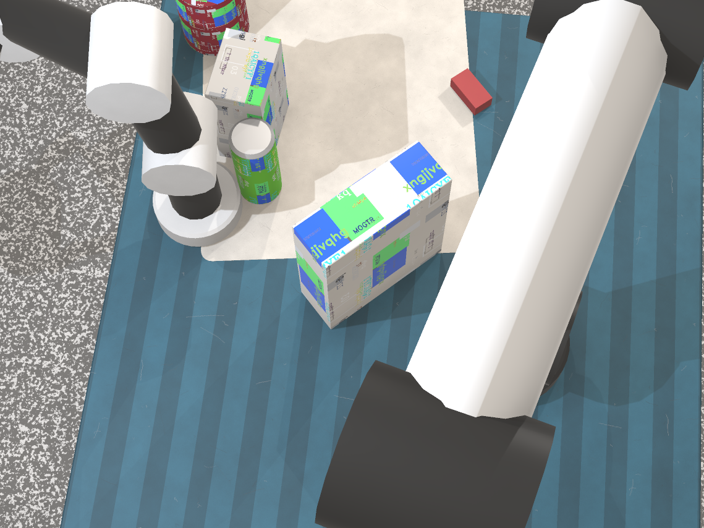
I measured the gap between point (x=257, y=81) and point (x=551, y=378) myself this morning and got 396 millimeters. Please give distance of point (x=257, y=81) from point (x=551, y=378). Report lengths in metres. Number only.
0.396
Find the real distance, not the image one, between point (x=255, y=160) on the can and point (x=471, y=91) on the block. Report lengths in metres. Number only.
0.268
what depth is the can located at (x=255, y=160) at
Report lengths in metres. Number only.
1.176
